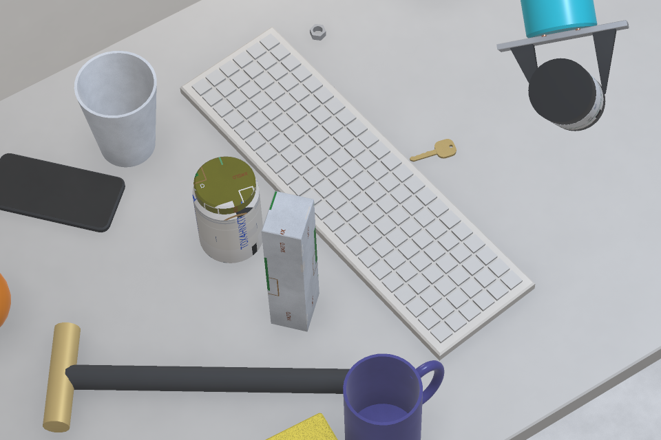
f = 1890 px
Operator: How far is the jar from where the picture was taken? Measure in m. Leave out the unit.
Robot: 1.88
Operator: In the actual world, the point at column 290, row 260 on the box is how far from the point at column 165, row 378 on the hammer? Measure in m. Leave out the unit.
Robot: 0.19
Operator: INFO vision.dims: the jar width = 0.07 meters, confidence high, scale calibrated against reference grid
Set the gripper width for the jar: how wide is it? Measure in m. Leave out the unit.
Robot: 0.07
